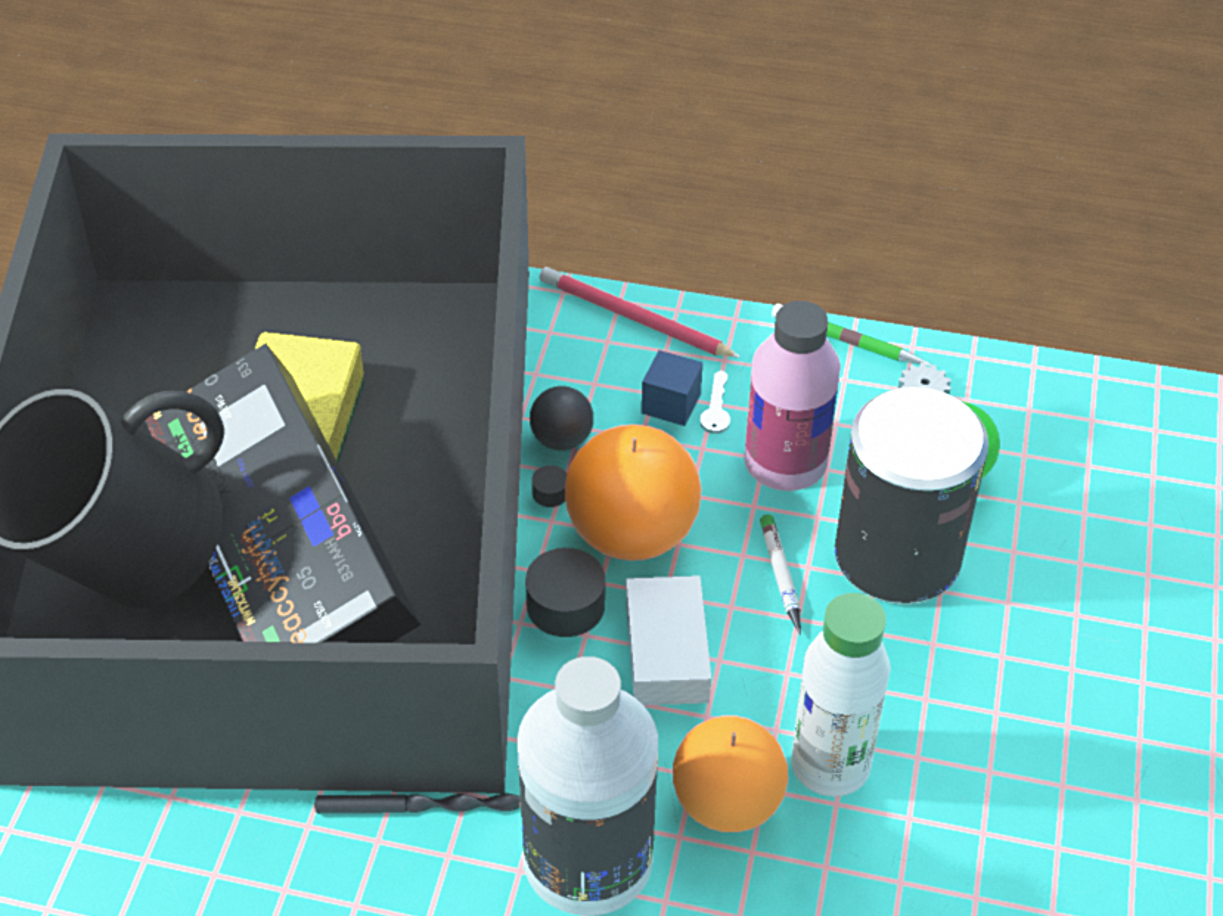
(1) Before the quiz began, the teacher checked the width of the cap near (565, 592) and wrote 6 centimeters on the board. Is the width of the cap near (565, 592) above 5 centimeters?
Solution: Yes.
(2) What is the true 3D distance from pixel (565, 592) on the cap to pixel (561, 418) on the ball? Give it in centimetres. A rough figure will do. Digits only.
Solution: 17
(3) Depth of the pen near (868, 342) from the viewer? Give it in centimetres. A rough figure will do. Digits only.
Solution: 172
